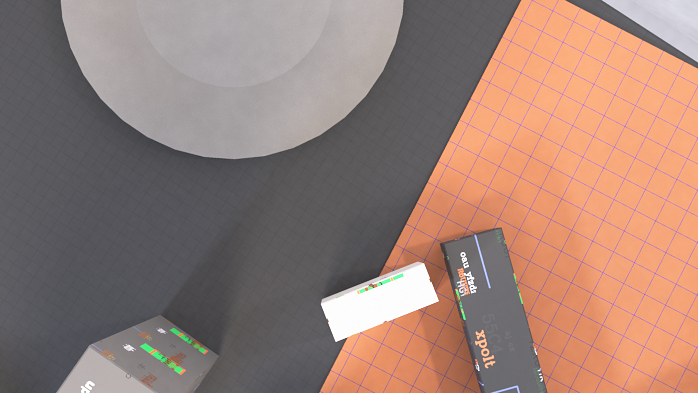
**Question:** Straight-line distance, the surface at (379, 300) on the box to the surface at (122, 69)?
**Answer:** 25.1cm

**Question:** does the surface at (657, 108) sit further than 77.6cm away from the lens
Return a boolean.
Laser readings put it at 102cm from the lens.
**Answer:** True

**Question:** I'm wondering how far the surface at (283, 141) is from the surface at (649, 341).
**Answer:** 29.8cm

